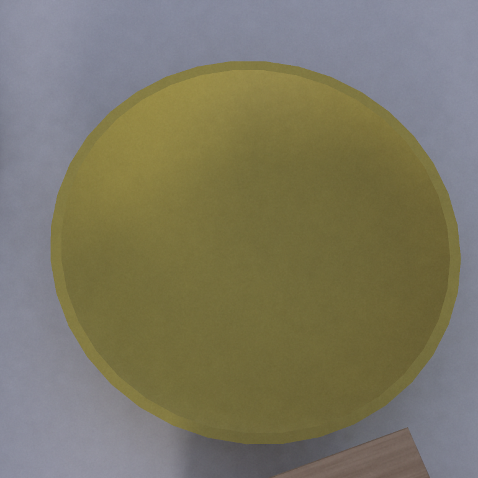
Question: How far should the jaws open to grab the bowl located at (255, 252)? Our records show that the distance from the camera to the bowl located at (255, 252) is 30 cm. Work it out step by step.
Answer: Depth = 30.0 cm (as stated)
Edge pixels: (50, 252), (460, 252)
Size in pixels = 460 - 50 = 410 px
Focal length ≈ 1330 px
Actual size = depth × size in pixels / focal length = 30.0 × 410 / 1330 = 9.2 cm
